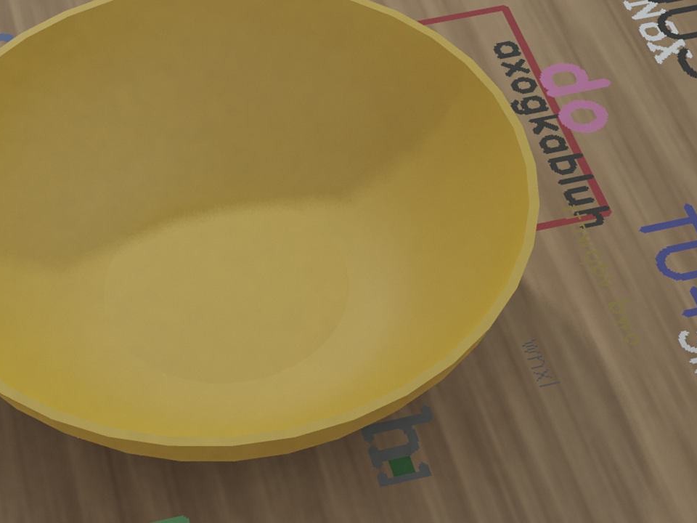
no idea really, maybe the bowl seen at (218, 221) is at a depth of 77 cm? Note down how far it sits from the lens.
59.2 cm.
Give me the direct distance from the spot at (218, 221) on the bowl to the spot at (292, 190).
2.8 cm.
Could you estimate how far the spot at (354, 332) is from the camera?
56 cm.
